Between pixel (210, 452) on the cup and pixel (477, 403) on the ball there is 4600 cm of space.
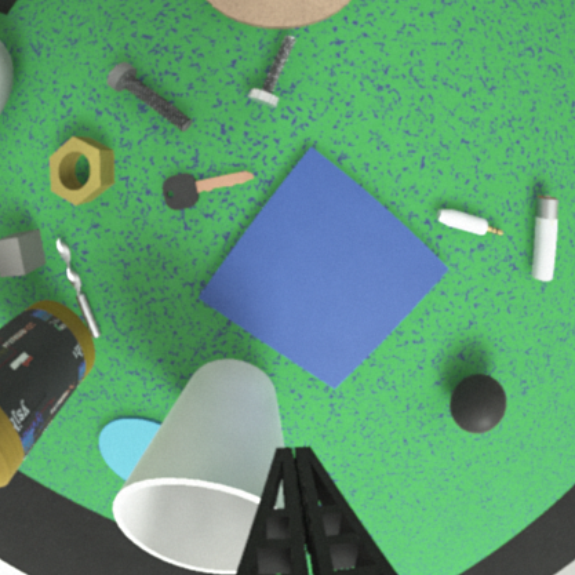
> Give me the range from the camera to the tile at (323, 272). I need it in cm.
18.6 cm
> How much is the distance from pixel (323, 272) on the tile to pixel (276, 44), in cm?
12.2 cm
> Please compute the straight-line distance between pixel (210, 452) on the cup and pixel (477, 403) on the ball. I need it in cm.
That 4600 cm doesn't fit this picture. I'd estimate 15.8 cm.
